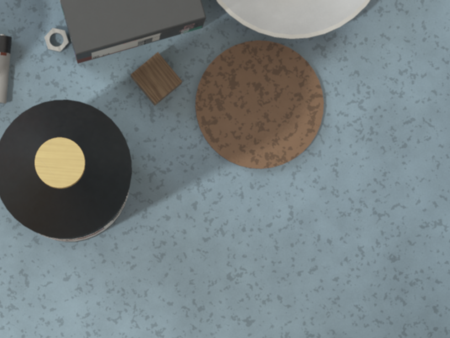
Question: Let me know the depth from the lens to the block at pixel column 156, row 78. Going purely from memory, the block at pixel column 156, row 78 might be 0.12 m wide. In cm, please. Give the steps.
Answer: Actual size ≈ 2.7 cm
Edge pixels: (142, 90), (170, 67)
Size in the image = sqrt((170 - 142)^2 + (90 - 67)^2) = 36 px
Focal length ≈ 2090 px
Depth = focal length * actual size / size in the image = 2090 * 2.7 / 36 = 156.8 cm
